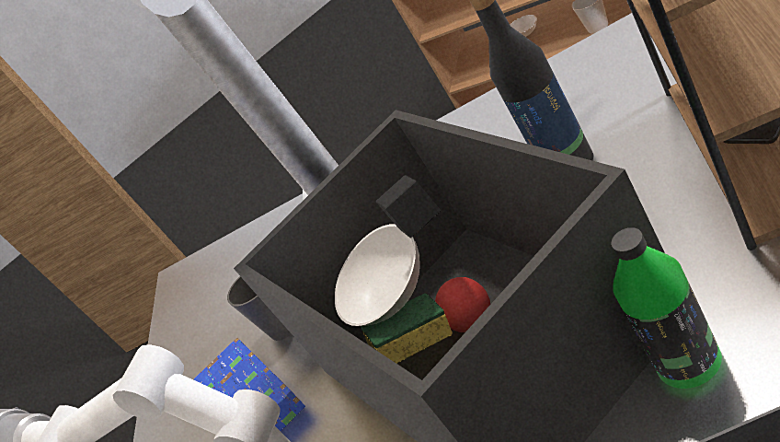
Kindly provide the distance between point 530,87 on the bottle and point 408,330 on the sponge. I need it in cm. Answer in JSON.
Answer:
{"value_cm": 35.9}
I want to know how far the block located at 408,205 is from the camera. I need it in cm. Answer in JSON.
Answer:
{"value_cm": 106.8}
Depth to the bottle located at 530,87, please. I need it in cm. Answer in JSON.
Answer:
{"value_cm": 117.3}
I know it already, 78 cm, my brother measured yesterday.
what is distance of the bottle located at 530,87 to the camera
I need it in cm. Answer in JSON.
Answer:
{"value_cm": 78}
